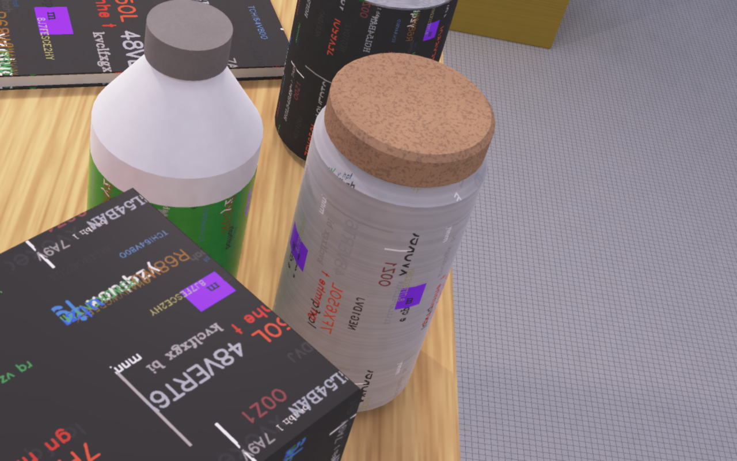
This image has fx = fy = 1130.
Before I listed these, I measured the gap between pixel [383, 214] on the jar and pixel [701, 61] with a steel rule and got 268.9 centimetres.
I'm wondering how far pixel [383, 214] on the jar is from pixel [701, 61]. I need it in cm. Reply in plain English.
268.9 centimetres
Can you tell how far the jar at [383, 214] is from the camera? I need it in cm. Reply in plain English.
That's 45.3 centimetres.
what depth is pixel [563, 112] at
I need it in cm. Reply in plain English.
Depth: 267.2 centimetres.
